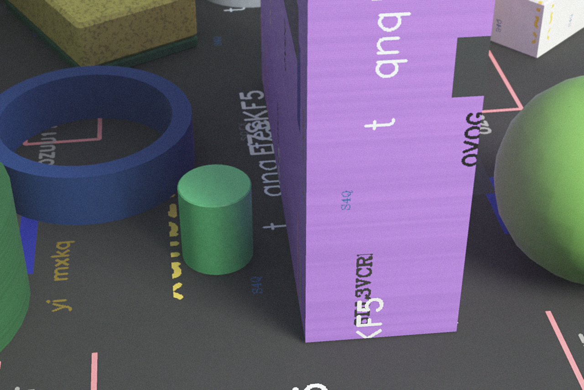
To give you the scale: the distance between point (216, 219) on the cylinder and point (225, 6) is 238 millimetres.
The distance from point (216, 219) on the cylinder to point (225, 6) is 238 millimetres.
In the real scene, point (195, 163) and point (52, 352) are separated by 128 millimetres, point to point.
